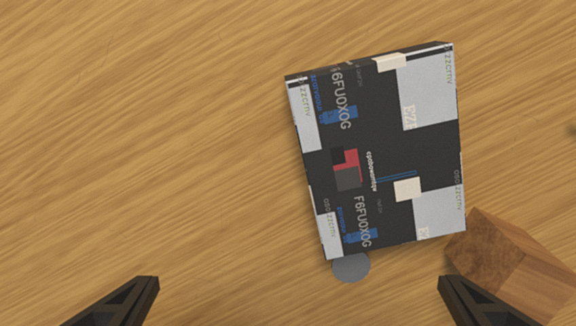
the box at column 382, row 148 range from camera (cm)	18.8
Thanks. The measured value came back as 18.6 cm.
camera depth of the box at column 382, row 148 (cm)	18.6
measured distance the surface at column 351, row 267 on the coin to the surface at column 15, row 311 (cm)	20.6
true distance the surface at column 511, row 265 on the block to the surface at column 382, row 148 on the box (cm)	8.2
